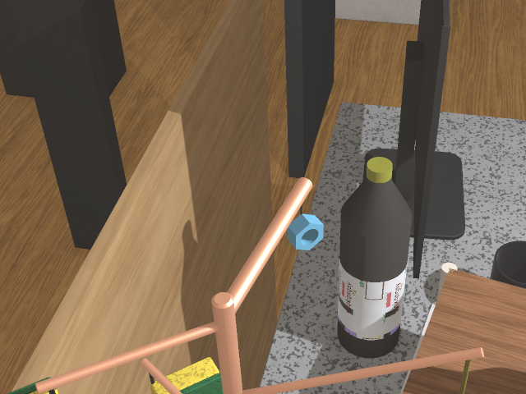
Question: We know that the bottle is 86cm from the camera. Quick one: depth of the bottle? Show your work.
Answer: Distance from the camera = 86.0 cm (your figure)
No estimate is needed, so the answer is 86.0 cm.
